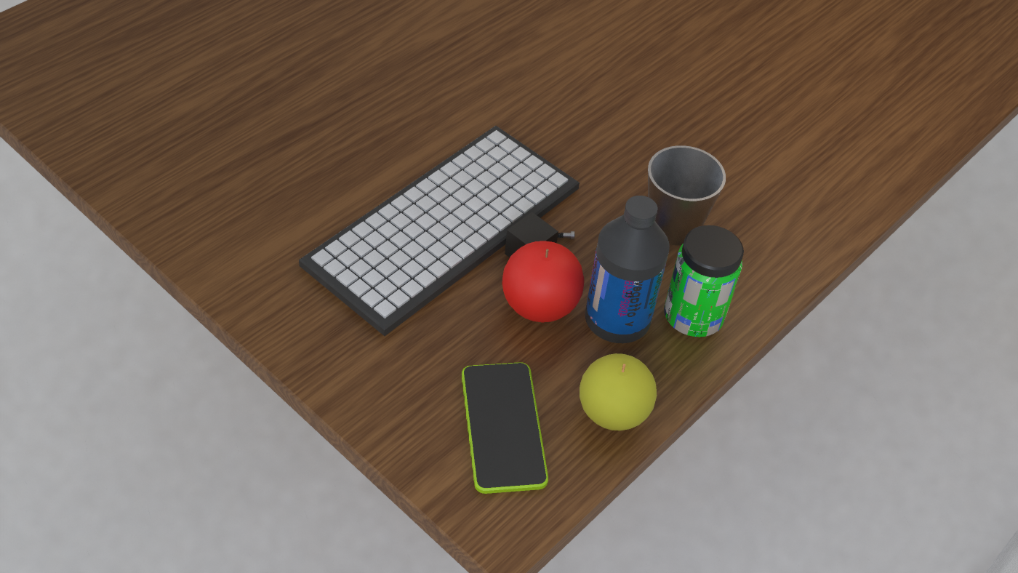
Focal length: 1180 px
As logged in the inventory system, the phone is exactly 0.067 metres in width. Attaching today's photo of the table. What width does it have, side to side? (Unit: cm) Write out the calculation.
True size: about 6.7 cm, as given
There's nothing to calculate: the width is 6.7 cm.
